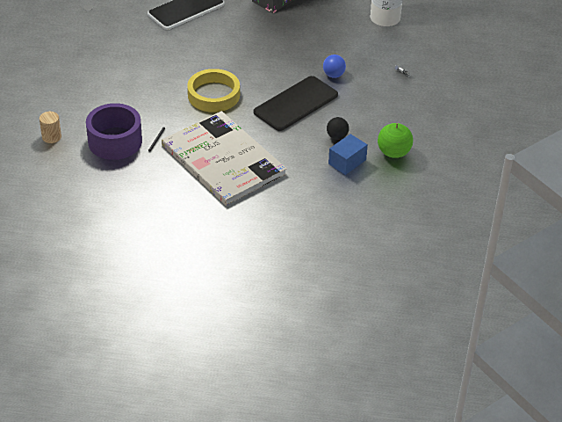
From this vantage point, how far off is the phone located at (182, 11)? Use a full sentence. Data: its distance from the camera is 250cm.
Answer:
The distance from the camera to the phone located at (182, 11) is 250cm.
